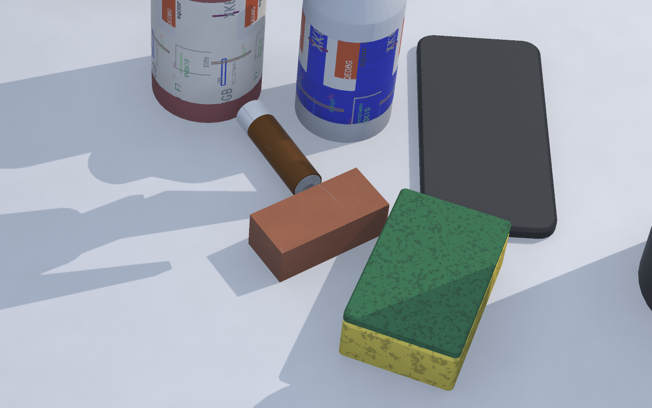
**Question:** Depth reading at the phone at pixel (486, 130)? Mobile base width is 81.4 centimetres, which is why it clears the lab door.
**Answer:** 95.1 centimetres.

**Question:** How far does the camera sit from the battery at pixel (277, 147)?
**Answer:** 91.7 centimetres.

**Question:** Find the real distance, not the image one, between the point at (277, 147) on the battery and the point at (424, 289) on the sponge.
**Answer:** 13.5 centimetres.

